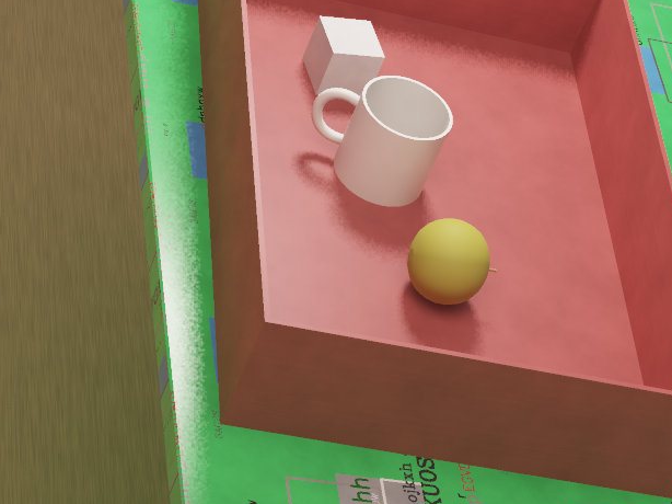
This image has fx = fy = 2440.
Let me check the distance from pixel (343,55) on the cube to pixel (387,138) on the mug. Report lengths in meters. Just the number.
0.14
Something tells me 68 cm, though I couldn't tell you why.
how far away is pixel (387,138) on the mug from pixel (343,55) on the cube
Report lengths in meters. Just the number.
0.14
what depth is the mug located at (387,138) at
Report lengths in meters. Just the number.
2.17
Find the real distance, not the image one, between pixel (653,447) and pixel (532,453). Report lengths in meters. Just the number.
0.1
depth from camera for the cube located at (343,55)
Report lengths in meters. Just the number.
2.27
